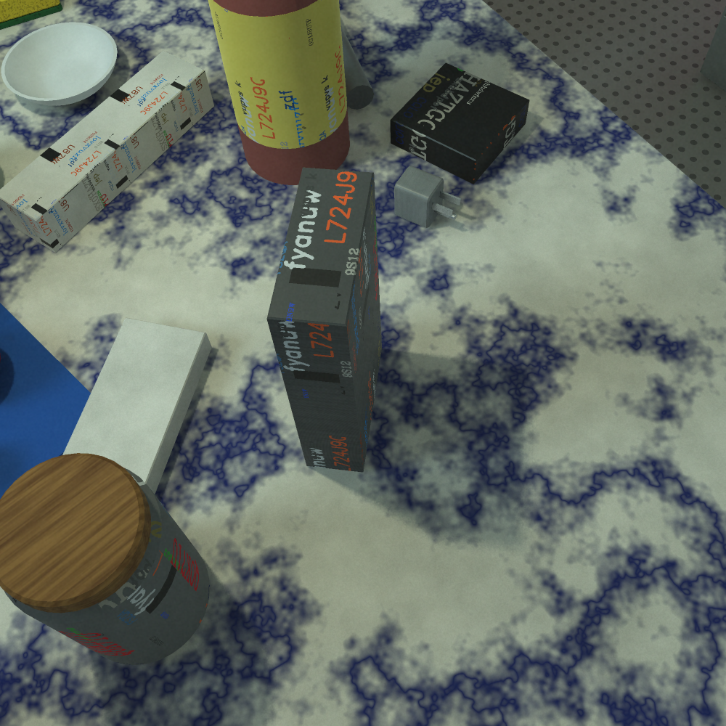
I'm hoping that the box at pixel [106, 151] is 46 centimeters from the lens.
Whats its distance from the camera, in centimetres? 61.6 centimeters
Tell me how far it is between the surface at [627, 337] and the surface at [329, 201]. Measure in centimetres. 26.3 centimeters
